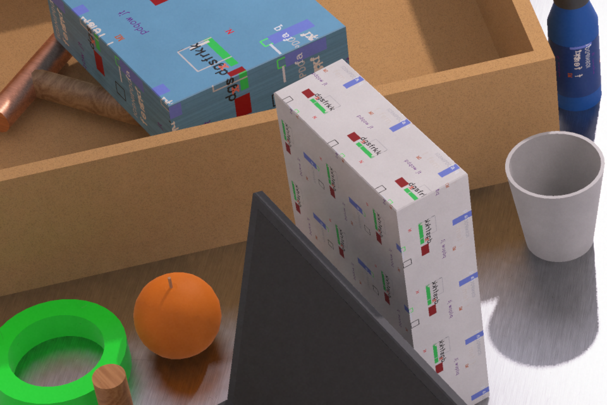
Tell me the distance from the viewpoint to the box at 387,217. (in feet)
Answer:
5.6 feet
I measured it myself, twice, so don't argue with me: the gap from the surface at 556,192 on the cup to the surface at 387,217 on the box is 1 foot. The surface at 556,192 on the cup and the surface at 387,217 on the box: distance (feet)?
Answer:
1 foot
